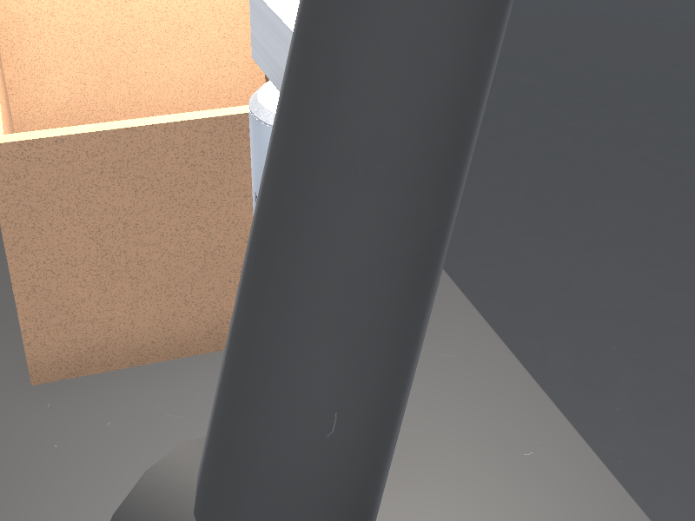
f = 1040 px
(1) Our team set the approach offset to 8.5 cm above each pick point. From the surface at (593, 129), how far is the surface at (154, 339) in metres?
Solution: 2.727 meters
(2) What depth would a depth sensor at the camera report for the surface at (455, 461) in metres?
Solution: 0.608 meters
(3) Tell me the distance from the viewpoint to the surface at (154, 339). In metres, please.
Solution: 0.674 meters
